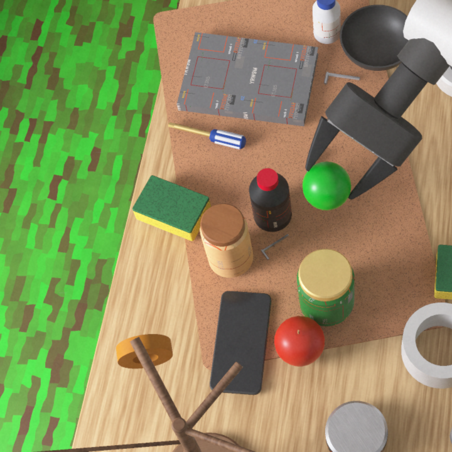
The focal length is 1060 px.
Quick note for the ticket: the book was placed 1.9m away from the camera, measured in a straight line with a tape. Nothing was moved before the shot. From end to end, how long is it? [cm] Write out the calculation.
Depth ≈ 190.0 cm, as given
Opposite edges: (185, 70), (311, 86)
Size in the image = √((311 − 185)² + (86 − 70)²) = 127 px
Real size = depth × size in the image ÷ focal length = 190.0 × 127 ÷ 1060 = 22.8 cm
